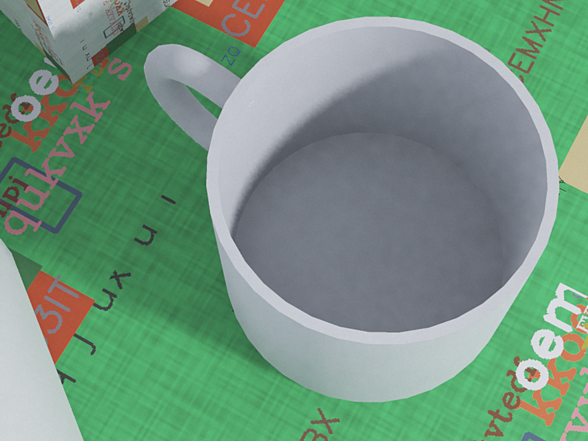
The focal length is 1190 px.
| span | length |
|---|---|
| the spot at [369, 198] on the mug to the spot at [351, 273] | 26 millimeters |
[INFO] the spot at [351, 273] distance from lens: 374 millimeters
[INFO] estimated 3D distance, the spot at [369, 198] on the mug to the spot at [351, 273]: 26 millimeters
